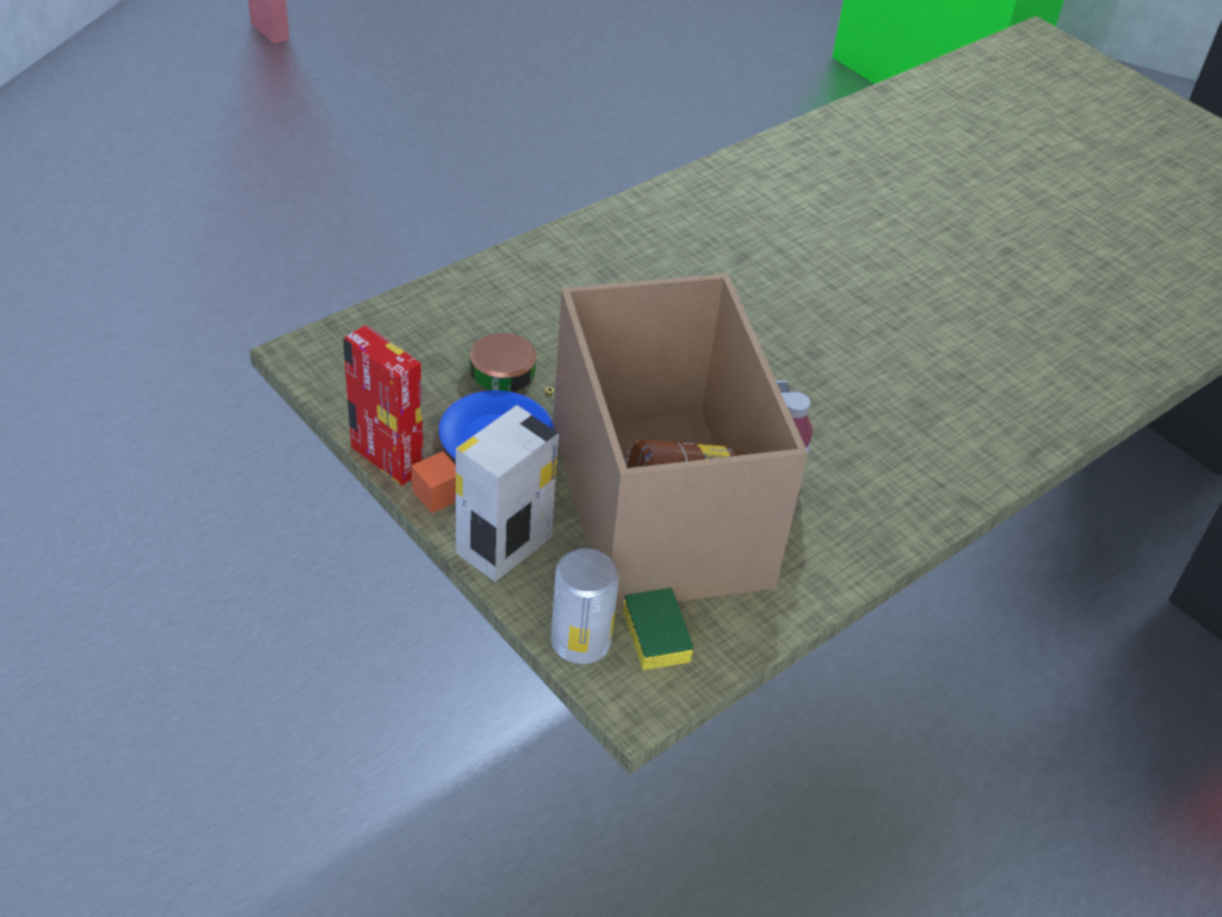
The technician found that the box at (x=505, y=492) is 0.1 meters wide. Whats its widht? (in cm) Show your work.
Real size = 10.0 cm (given)
No estimate is needed, so the answer is 10.0 cm.
